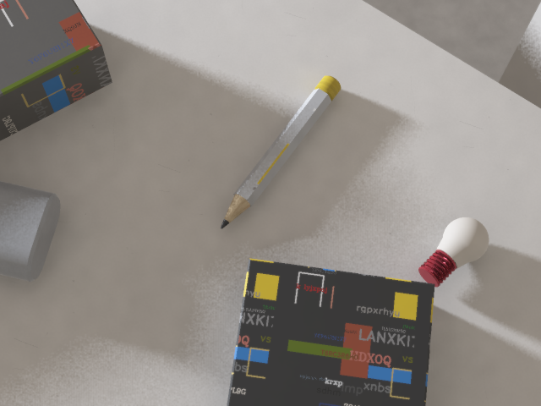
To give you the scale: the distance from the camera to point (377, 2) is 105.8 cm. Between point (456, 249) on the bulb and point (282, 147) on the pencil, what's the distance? about 9 cm
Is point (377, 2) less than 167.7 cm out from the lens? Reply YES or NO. YES
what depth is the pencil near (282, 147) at about 43.1 cm
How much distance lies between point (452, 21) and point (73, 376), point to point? about 76.2 cm
